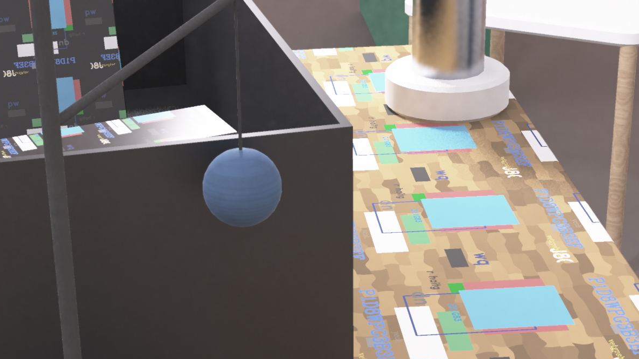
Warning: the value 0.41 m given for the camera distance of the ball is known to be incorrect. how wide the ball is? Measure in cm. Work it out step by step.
Depth ≈ 74.9 cm
Edges: (202, 187), (281, 187)
Apparent size = 281 - 202 = 79 px
Focal length ≈ 1410 px
Real size = depth · apparent size / focal length = 74.9 · 79 / 1410 = 4.2 cm
